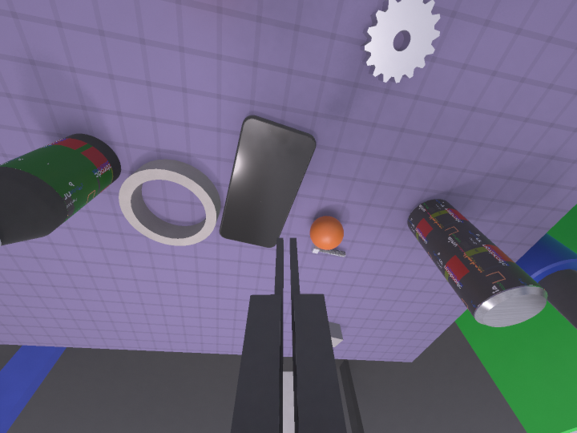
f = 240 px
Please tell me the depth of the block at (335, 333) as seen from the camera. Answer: 0.416 m
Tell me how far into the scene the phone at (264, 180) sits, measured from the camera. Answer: 0.252 m
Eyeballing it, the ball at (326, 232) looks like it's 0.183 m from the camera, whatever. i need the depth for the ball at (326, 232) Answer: 0.262 m
